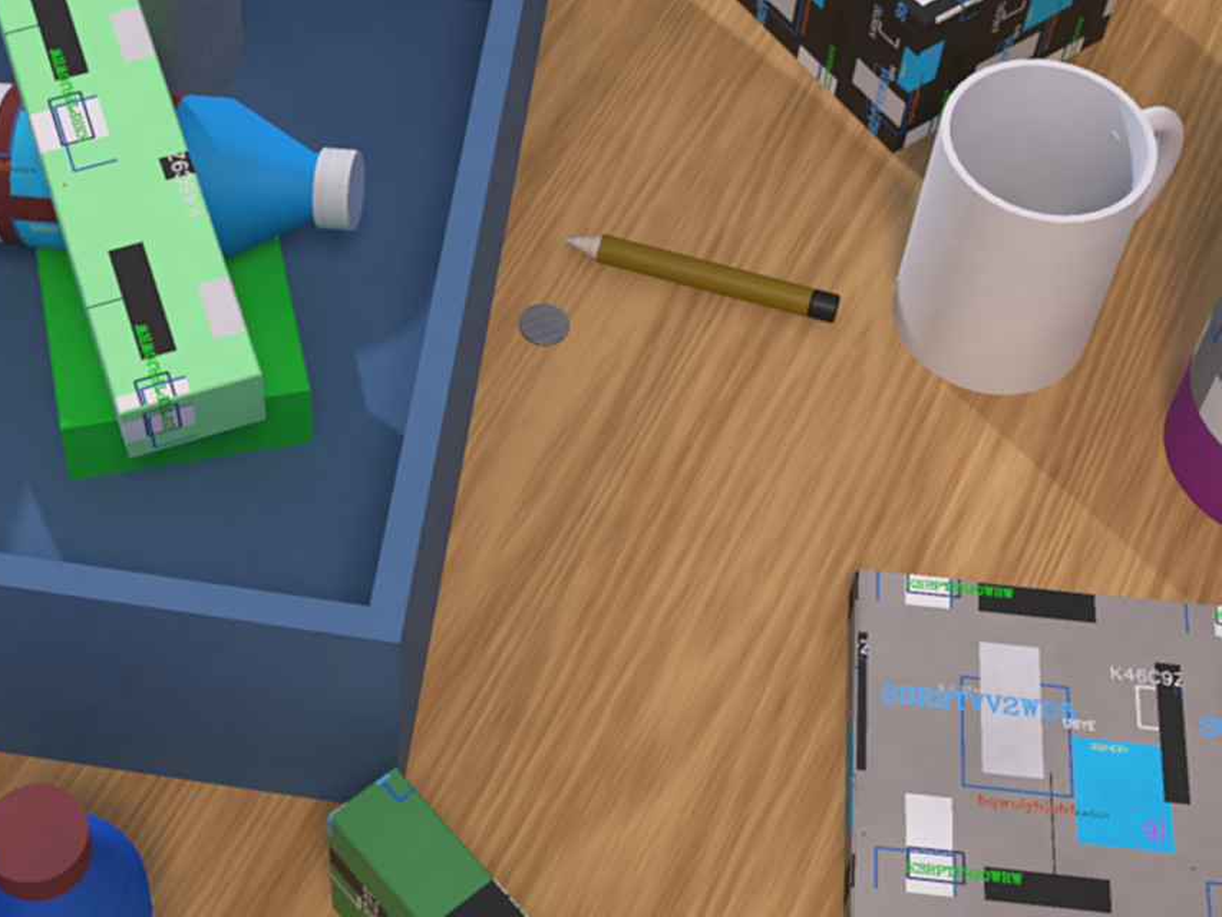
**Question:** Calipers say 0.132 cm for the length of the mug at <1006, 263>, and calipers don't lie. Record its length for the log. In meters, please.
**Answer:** About 0.132 m, going by the photo. Is 0.132 cm a typo?

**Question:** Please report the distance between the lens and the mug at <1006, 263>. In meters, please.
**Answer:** around 0.895 m

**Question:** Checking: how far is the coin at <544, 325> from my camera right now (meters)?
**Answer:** around 0.97 m

